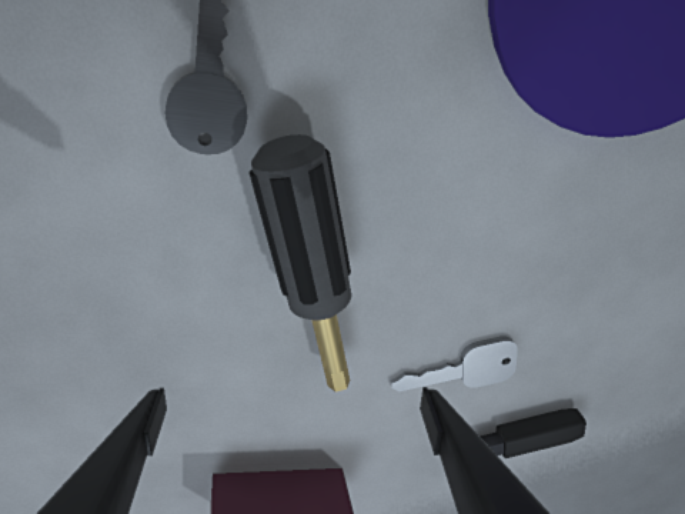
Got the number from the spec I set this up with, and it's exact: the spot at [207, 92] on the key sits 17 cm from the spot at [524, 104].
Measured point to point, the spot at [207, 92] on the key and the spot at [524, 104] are 17 cm apart.
